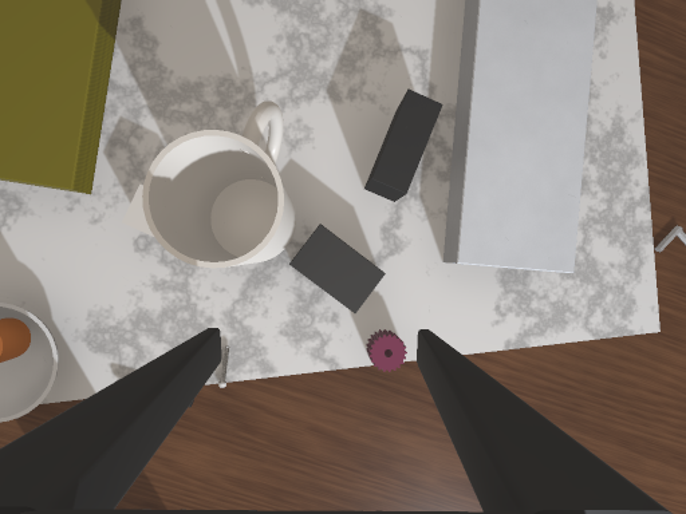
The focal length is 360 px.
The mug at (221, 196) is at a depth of 28.3 centimeters.
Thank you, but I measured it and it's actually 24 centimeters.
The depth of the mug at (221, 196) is 24 centimeters.
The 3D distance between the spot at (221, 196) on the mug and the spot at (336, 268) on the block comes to 9.3 centimeters.
